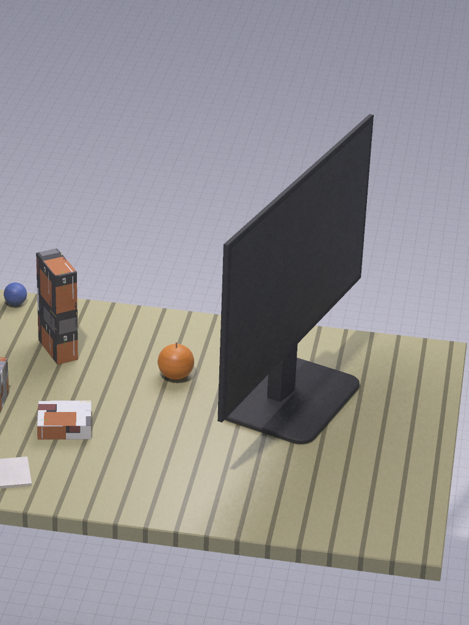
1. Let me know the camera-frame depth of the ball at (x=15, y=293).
Approximately 3.36 m.
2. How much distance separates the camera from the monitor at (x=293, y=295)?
3.03 m, roughly.
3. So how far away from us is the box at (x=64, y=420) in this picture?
About 3.05 m from the camera.
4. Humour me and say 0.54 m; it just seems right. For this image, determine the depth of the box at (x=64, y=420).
About 3.05 m from the camera.
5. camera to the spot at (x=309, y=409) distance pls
Roughly 3.12 m from the viewpoint.
